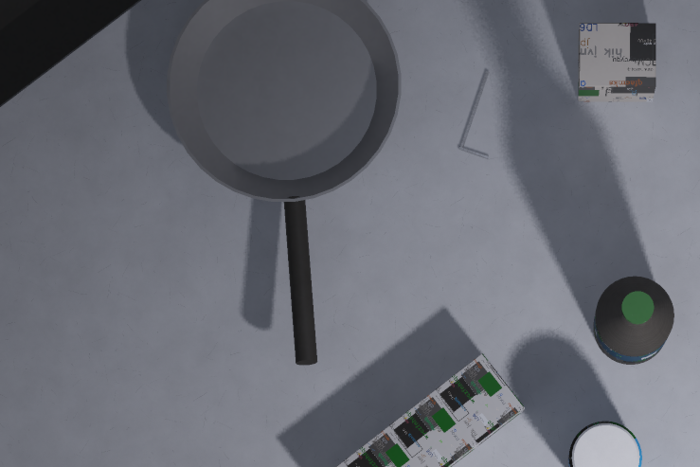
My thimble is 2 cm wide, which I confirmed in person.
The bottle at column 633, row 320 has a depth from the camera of 334 cm.
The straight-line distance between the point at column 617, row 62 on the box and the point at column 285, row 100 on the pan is 36 cm.
